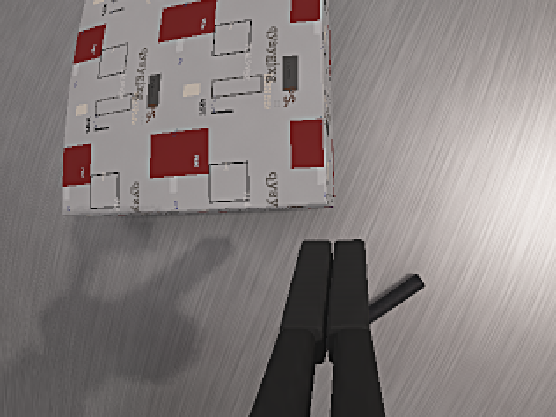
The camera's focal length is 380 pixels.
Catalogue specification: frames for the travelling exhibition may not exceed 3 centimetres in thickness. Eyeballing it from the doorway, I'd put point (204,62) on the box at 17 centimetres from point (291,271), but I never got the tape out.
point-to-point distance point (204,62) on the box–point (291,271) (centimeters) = 14
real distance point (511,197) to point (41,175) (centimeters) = 37
